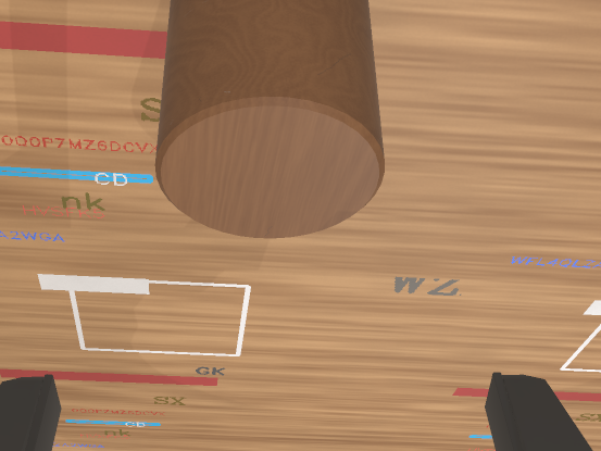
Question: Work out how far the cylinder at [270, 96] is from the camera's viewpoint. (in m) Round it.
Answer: 0.17 m

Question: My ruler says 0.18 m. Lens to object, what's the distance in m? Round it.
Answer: 0.18 m

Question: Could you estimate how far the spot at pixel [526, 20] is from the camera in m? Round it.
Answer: 0.26 m

